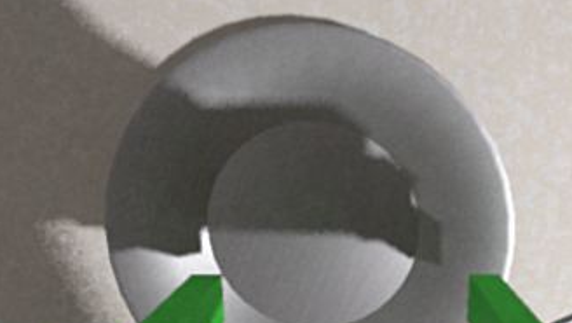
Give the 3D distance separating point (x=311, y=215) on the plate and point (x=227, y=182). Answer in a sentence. A straight line from point (x=311, y=215) on the plate to point (x=227, y=182) would be 4.3 centimetres long.
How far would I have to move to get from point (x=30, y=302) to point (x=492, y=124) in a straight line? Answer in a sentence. In the real scene, point (x=30, y=302) and point (x=492, y=124) are separated by 25.1 centimetres, point to point.
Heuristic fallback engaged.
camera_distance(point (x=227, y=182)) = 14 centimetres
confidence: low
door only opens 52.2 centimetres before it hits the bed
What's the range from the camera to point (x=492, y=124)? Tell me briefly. Measured from the camera, point (x=492, y=124) is 16.9 centimetres away.
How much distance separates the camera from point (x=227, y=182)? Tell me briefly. Point (x=227, y=182) is at a depth of 19.8 centimetres.
